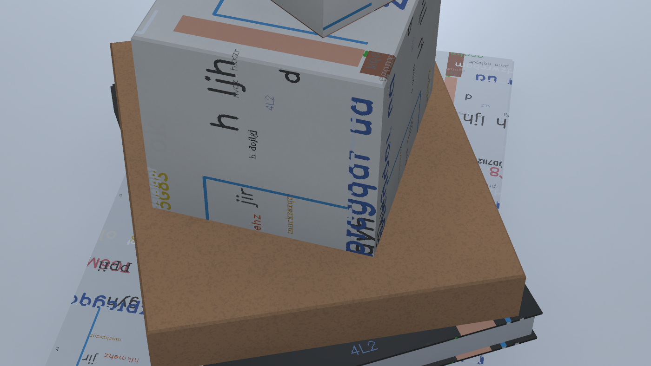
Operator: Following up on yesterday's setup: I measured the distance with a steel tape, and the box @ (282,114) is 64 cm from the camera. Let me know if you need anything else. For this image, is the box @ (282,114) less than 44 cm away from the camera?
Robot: nope
